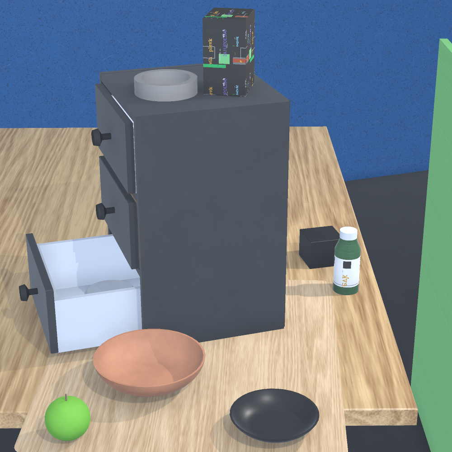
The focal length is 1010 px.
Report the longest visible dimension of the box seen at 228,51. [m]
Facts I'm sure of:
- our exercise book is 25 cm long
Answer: About 0.13 m, I think.
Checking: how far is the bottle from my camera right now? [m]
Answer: I'd estimate 1.74 m.
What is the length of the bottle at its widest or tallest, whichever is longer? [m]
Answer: Somewhere around 0.12 m.
